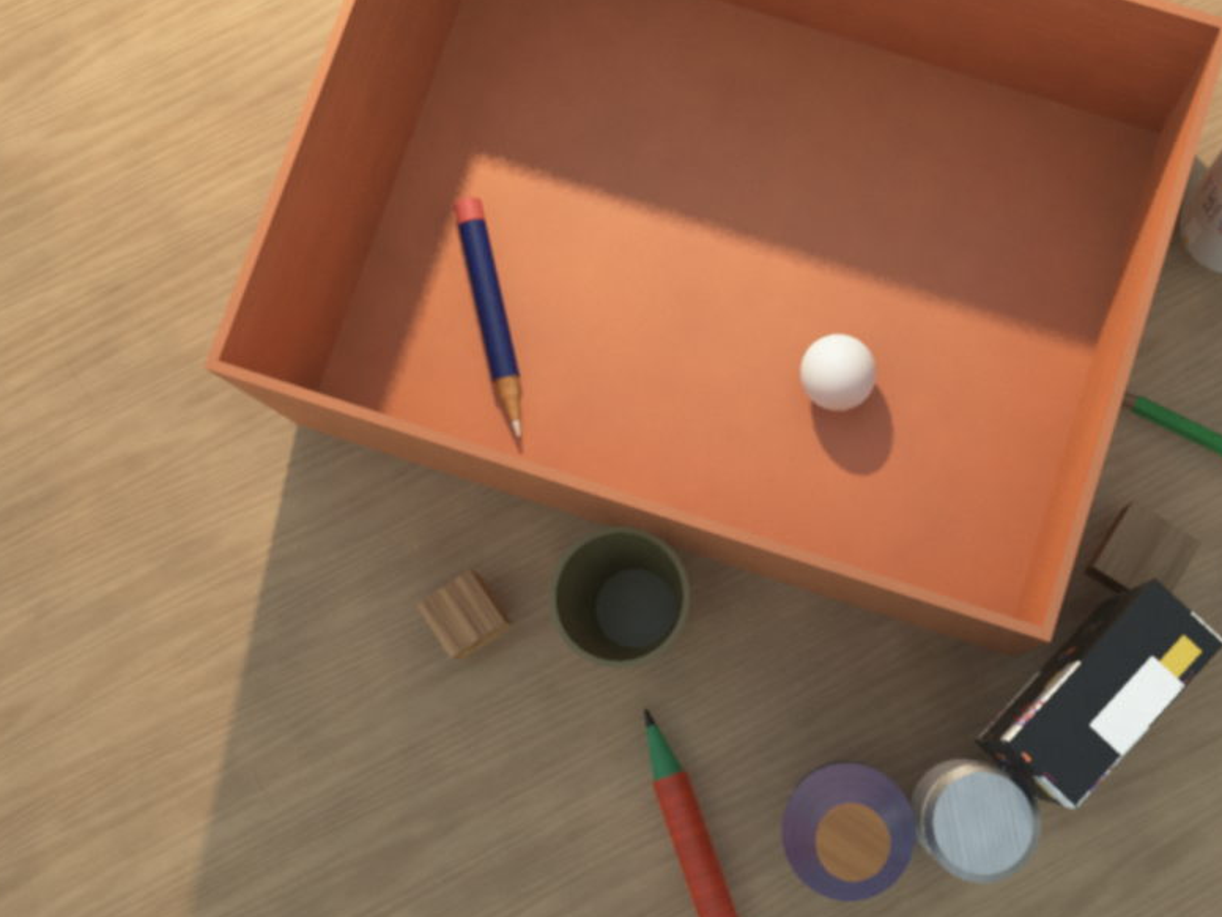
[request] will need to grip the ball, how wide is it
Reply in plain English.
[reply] The width of the ball is 3.8 centimeters.
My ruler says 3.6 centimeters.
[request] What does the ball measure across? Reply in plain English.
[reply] The width of the ball is 3.6 centimeters.
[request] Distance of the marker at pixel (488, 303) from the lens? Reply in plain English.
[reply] The camera sees the marker at pixel (488, 303) at a depth of 100.7 centimeters.
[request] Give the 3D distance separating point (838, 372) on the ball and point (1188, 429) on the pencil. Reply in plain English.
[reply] The segment joining point (838, 372) on the ball and point (1188, 429) on the pencil has a length of 17.7 centimeters.
